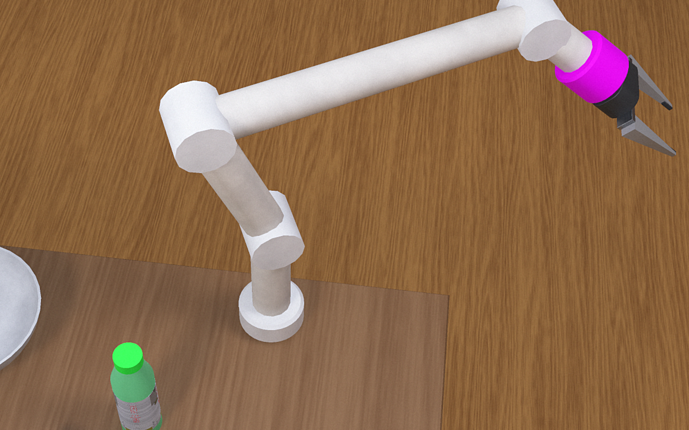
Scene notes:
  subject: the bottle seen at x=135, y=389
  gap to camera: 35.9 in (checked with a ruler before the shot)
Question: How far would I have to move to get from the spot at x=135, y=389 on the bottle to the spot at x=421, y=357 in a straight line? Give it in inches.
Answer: 10.8

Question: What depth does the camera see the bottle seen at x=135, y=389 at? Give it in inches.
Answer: 35.9

